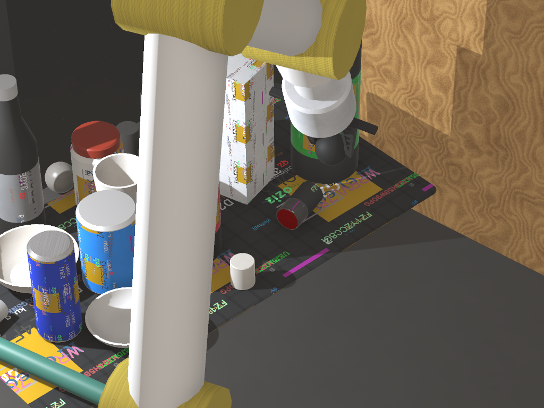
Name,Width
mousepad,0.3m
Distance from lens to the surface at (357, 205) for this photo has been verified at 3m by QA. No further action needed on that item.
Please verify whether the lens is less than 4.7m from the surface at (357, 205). yes
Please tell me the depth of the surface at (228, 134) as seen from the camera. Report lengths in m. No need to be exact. Depth: 2.9m.
